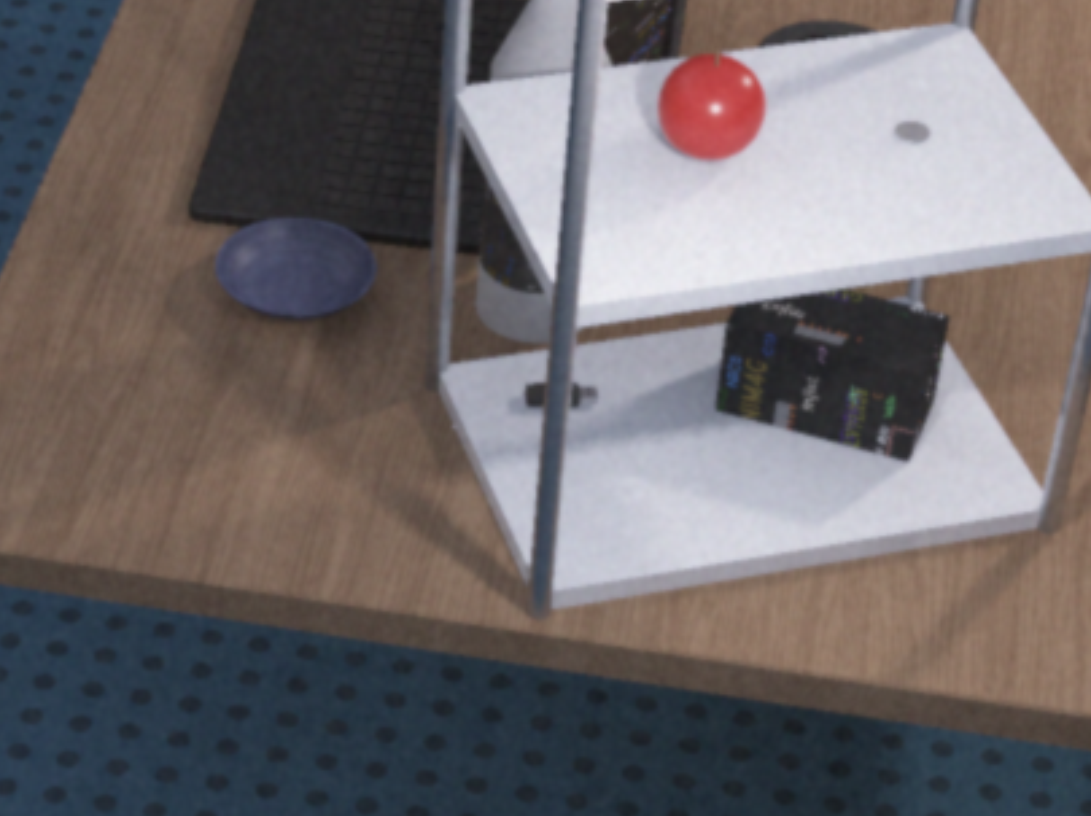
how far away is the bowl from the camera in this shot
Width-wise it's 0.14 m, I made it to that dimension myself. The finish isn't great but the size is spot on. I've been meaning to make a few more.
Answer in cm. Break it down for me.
Real size = 14.0 cm (your figure)
Edge pixels: (216, 269), (375, 269)
Size in the image = 375 - 216 = 159 px
Focal length ≈ 3390 px
Distance from the camera = focal length × real size / size in the image = 3390 × 14.0 / 159 = 298.5 cm
